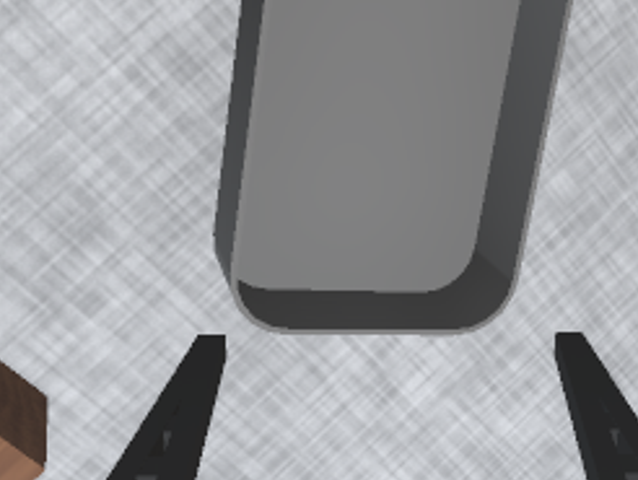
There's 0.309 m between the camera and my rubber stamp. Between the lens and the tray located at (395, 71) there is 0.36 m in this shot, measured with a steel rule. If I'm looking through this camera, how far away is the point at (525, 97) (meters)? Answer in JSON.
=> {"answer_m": 0.357}
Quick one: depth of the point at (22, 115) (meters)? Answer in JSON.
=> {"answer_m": 0.335}
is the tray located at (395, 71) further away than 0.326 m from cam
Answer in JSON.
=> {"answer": true}
